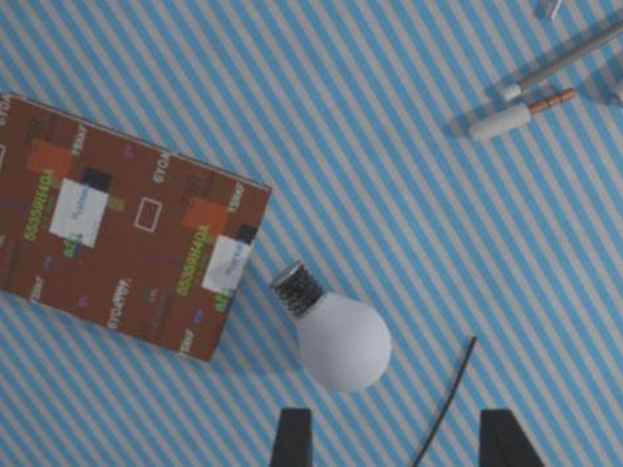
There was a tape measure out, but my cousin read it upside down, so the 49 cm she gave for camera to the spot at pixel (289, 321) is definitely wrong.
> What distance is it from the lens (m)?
0.376m.
